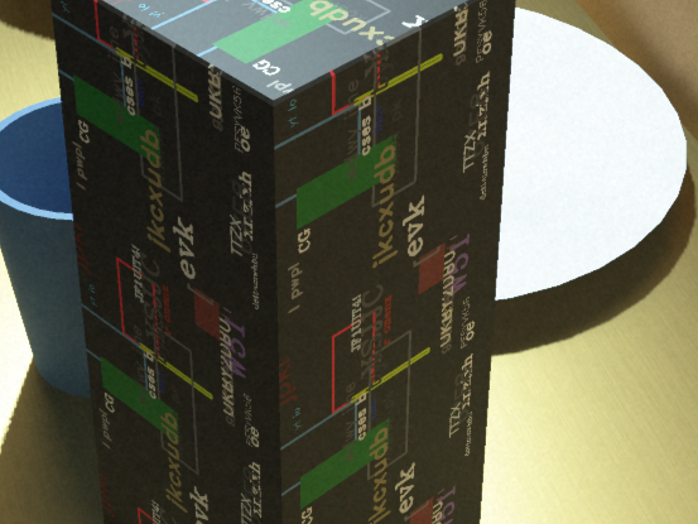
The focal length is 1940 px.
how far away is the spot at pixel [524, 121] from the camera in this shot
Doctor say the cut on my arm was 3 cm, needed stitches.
Around 74 cm.
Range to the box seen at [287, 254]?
Around 44 cm.
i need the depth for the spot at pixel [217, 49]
Around 42 cm.
